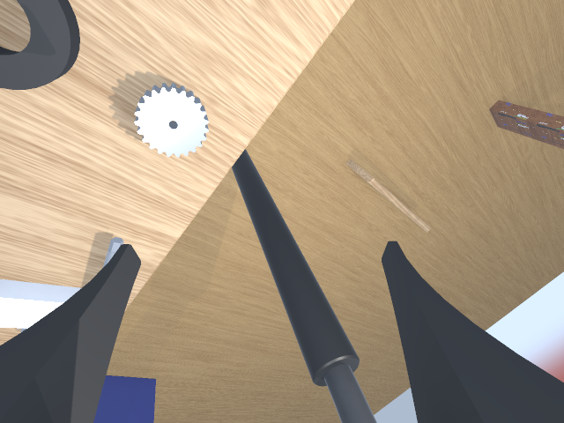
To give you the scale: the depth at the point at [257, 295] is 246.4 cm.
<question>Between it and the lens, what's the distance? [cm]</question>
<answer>The camera is 246.4 cm from the point at [257, 295].</answer>
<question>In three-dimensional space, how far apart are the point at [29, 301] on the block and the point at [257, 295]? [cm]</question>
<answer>225 cm</answer>
